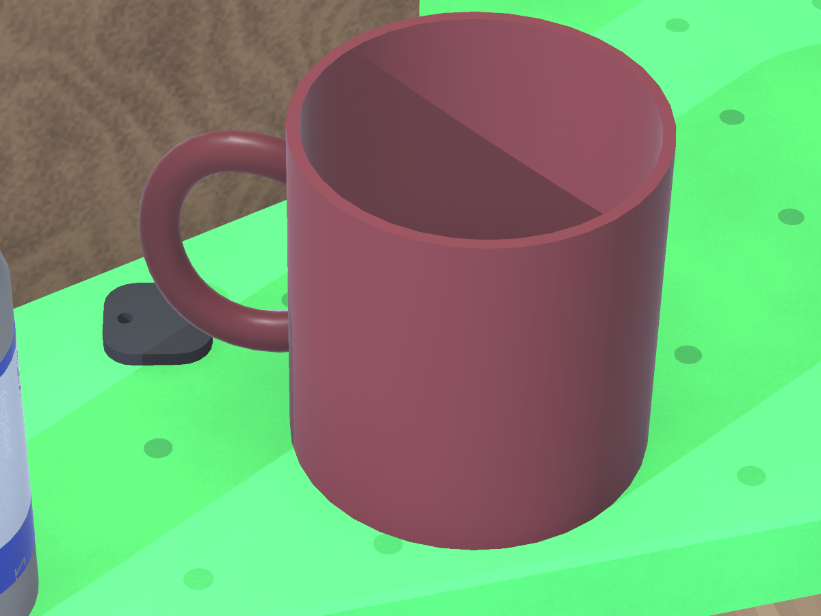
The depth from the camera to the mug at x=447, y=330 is 644 mm.
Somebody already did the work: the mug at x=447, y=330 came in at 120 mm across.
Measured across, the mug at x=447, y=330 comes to 120 mm.
